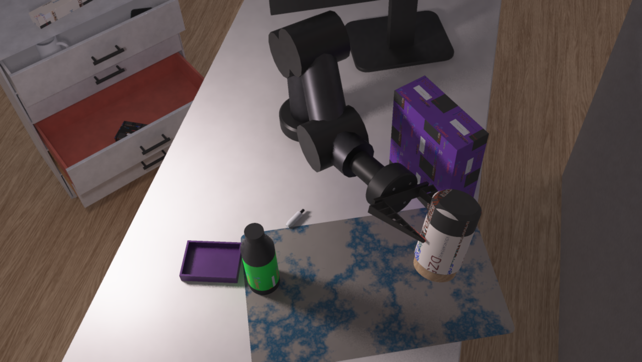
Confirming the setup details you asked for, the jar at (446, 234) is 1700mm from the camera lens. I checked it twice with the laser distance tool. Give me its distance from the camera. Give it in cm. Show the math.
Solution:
Depth: about 170.0 cm (given)
No estimate is needed, so the answer is 170.0 cm.
